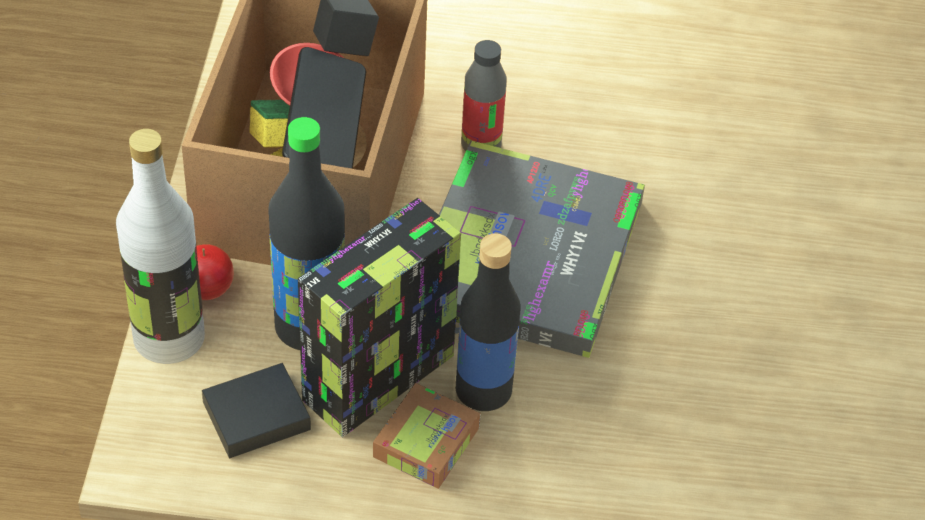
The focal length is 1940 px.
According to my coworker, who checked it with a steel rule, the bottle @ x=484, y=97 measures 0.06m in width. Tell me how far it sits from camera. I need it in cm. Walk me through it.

Actual size ~ 6.0 cm (from the question)
Edge pixels: (464, 94), (505, 97)
Size in the image = sqrt((505 - 464)**2 + (97 - 94)**2) = 41 px
Distance = focal length * actual size / size in the image = 1940 * 6.0 / 41 = 283.9 cm
